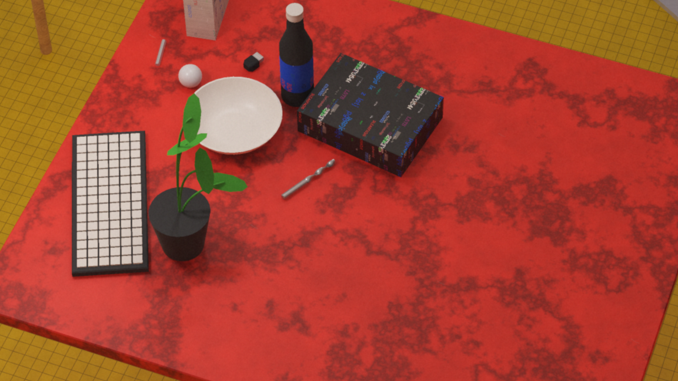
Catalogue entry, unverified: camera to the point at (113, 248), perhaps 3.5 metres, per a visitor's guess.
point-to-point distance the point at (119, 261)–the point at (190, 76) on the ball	0.41 metres.
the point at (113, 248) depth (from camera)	3.52 metres.
